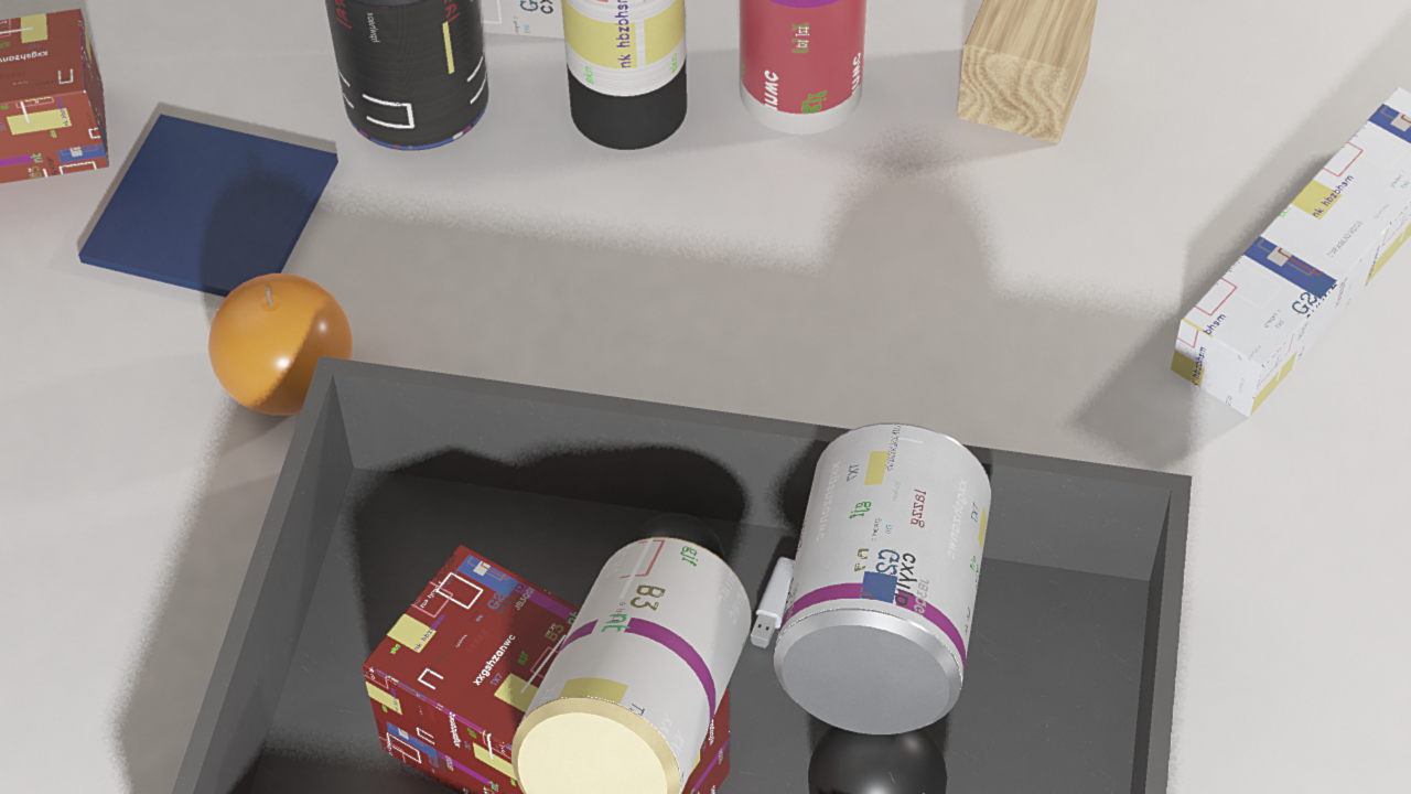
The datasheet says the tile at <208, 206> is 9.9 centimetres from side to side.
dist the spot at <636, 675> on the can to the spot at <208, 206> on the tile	42.6 centimetres
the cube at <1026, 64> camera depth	124.6 centimetres
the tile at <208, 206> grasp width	9.9 centimetres
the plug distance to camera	110.6 centimetres
